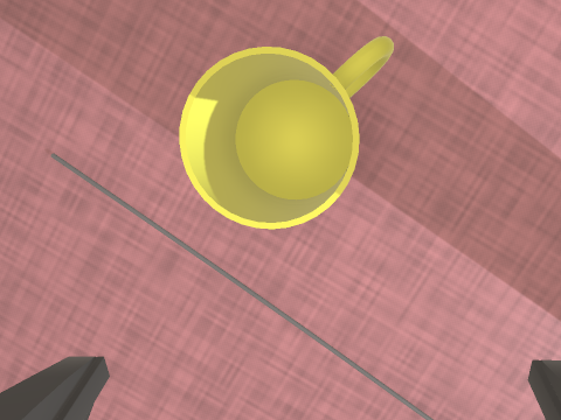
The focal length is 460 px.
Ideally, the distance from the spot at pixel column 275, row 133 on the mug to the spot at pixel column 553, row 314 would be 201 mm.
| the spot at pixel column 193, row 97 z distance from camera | 216 mm. |
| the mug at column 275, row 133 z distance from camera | 300 mm. |
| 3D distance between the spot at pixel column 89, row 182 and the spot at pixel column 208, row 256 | 94 mm. |
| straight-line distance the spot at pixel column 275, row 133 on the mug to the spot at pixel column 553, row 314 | 222 mm. |
